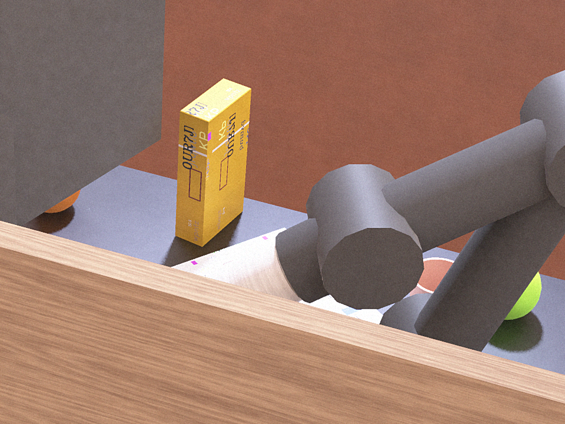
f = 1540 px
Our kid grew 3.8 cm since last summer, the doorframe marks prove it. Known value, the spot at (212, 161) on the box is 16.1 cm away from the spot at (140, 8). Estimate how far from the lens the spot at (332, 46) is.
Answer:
Approximately 164.5 cm.
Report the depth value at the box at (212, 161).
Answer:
Approximately 133.2 cm.
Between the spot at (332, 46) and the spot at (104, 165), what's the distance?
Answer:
Approximately 43.6 cm.
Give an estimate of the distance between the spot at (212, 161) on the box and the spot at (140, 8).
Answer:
16.1 cm.
